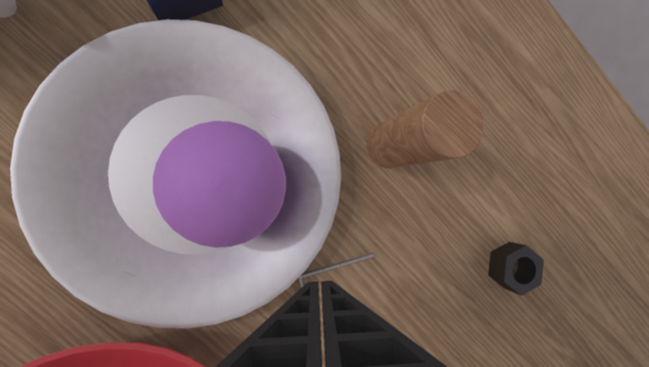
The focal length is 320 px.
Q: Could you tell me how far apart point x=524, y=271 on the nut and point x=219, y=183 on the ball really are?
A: ~23.6 cm.
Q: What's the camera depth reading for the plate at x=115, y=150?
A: ~19.3 cm.
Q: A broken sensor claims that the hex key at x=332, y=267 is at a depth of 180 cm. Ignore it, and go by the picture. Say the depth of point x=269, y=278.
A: ~19.7 cm.
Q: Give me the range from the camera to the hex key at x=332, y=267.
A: ~22 cm.
